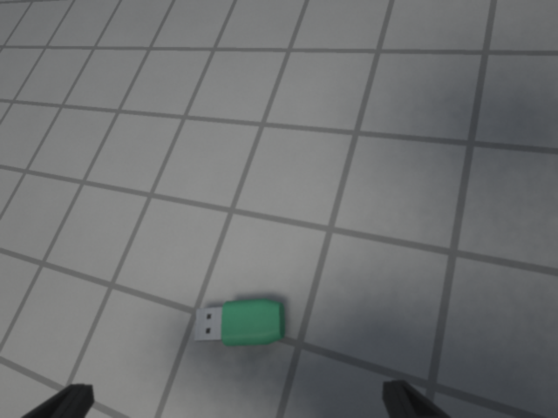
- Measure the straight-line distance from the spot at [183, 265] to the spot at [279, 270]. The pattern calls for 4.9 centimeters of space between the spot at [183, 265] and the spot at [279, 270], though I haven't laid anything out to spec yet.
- Approx. 4.4 centimeters.
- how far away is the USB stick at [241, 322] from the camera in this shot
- Approx. 14.3 centimeters.
